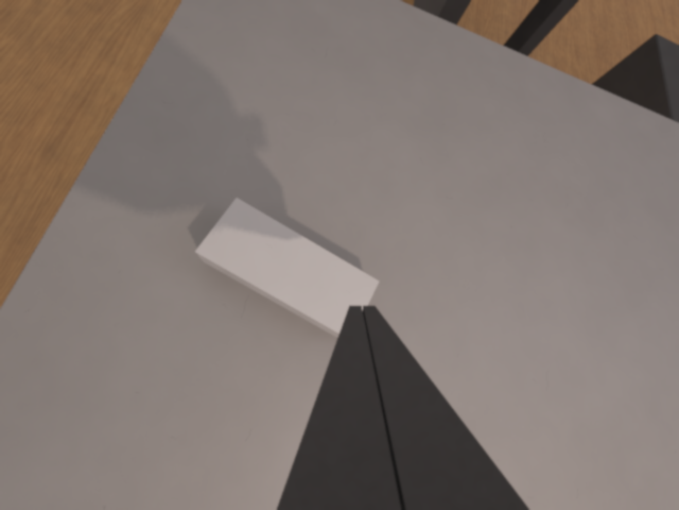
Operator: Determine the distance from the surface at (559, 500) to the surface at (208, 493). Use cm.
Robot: 27 centimeters
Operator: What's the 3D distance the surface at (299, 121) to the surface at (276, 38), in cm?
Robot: 10 centimeters
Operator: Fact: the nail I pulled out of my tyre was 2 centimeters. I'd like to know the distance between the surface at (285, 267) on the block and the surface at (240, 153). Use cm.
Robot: 12 centimeters
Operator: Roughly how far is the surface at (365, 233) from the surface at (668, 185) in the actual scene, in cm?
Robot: 43 centimeters
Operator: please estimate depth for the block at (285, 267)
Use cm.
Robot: 21 centimeters
